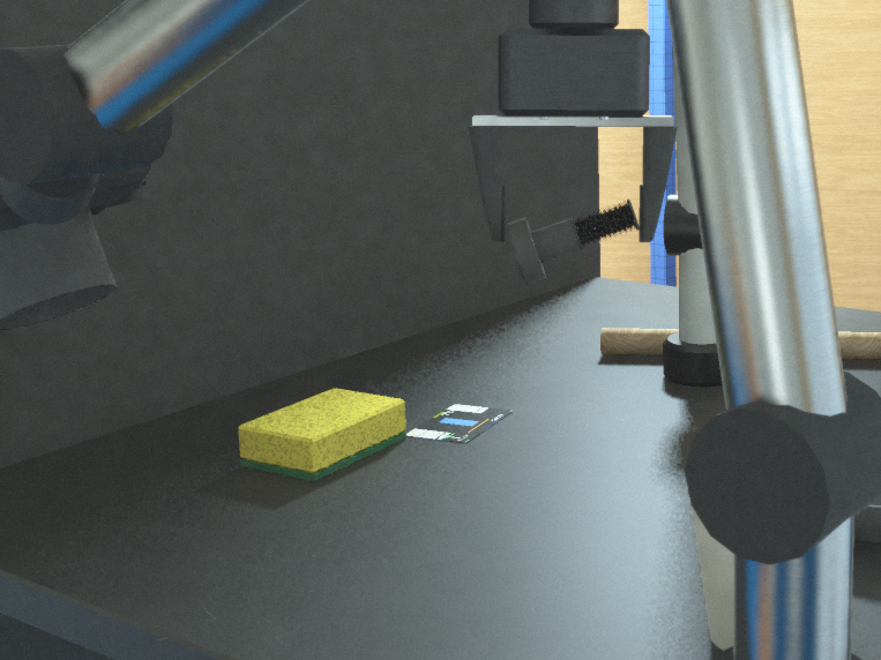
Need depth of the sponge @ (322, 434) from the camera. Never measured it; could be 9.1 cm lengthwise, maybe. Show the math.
Real size ~ 12.8 cm
Endpoints: (243, 466), (404, 403)
Apparent size = sqrt((404 - 243)**2 + (466 - 403)**2) = 173 px
Focal length ~ 1390 px
Distance = focal length * real size / apparent size = 1390 * 12.8 / 173 = 102.8 cm
